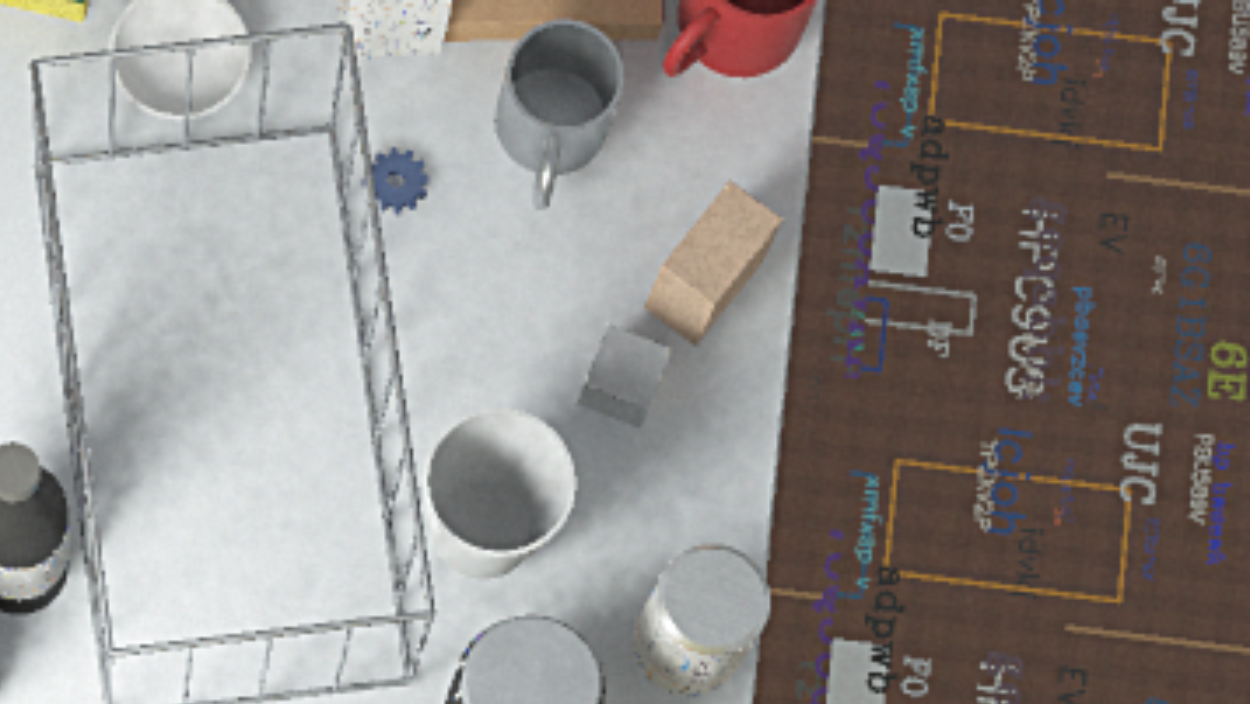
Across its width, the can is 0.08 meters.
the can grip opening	0.08 meters.
